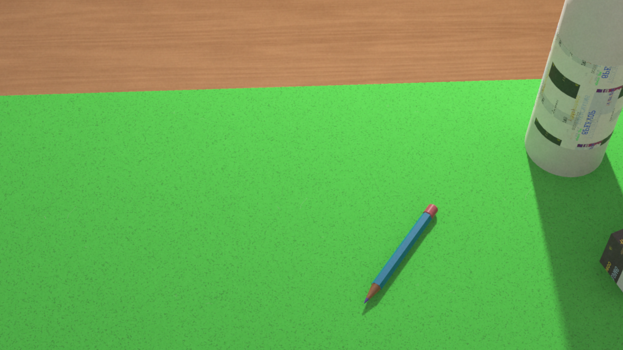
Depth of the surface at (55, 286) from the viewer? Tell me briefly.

38.5 inches.

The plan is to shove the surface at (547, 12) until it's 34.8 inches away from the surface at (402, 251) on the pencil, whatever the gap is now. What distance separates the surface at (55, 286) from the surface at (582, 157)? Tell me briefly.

About 19.2 inches, straight-line.

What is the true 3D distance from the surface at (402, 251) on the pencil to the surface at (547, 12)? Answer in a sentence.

The distance is about 48.8 inches.

